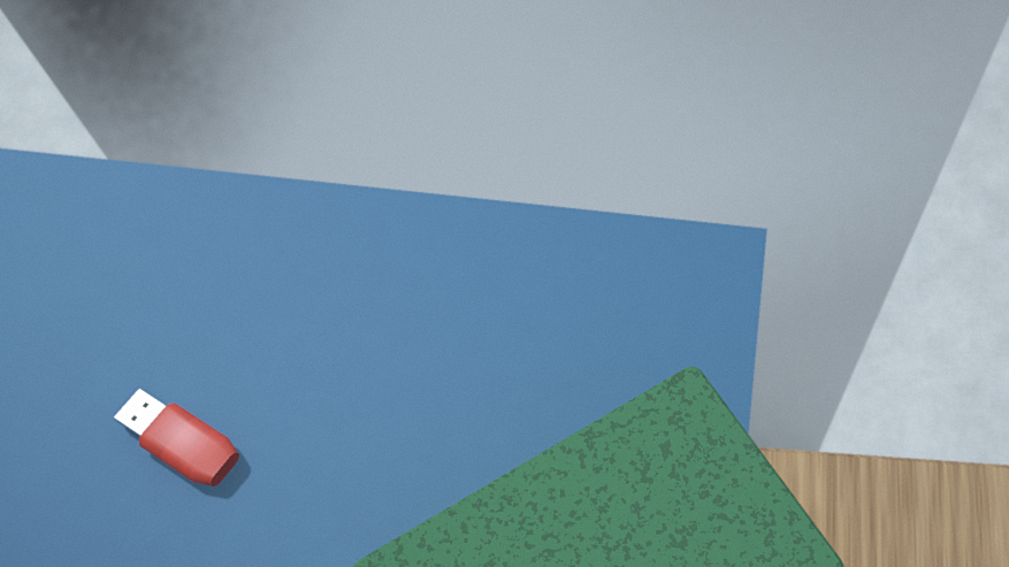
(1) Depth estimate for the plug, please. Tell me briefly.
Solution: It's roughly 34.4 centimeters from the lens.
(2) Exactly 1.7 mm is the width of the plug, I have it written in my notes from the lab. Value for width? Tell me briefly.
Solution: It looks closer to 1.7 centimeters, so I'd double-check that 1.7 mm.
